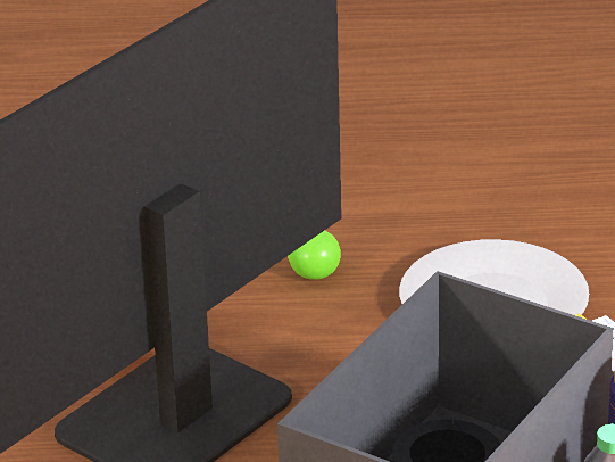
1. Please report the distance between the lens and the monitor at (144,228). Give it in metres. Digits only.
2.46
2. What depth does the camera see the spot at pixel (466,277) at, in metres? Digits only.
2.82
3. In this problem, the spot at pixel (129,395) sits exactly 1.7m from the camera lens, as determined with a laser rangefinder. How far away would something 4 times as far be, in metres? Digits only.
6.8
